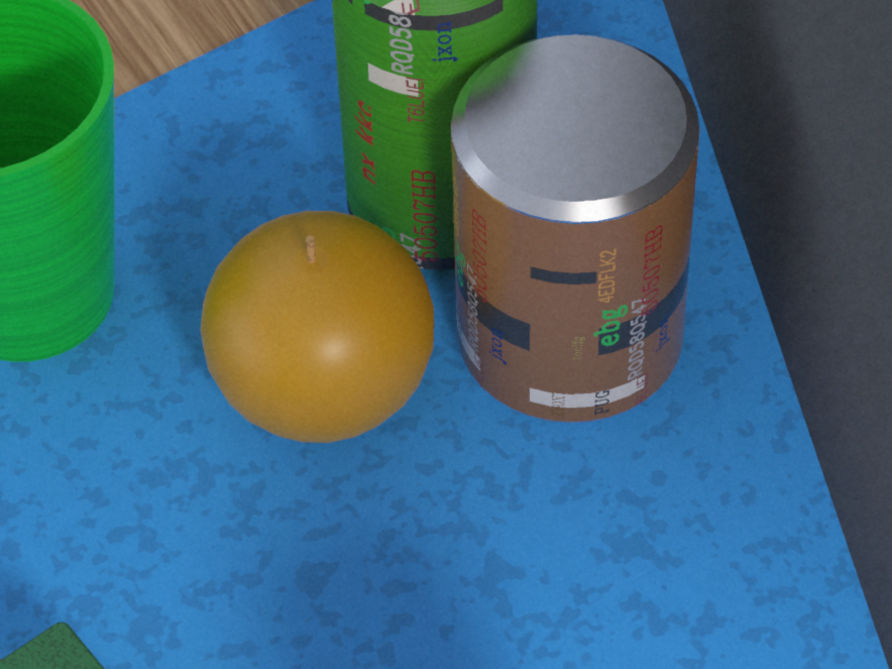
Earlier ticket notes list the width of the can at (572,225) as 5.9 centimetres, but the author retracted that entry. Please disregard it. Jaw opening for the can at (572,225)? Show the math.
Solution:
Distance from the camera ≈ 81.9 cm
Opposite edges: (454, 219), (690, 238)
Span in the image = sqrt((690 - 454)^2 + (238 - 219)^2) = 237 px
Focal length ≈ 2700 px
Real span = distance from the camera * span in the image / focal length = 81.9 * 237 / 2700 = 7.2 cm
